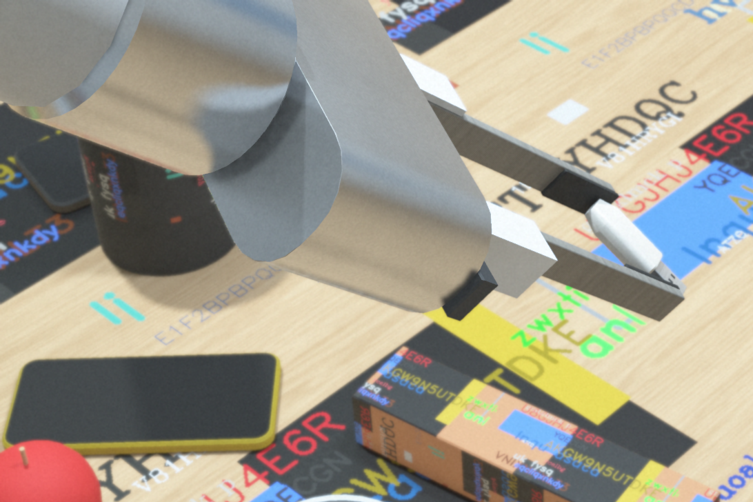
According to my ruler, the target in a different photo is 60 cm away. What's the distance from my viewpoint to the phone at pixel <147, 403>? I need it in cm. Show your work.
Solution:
Physical size ≈ 14.6 cm
Opposite edges: (9, 408), (278, 400)
Apparent size = √((278 - 9)² + (408 - 400)²) = 269 px
Focal length ≈ 1770 px
Distance = focal length · physical size / apparent size = 1770 · 14.6 / 269 = 96.1 cm
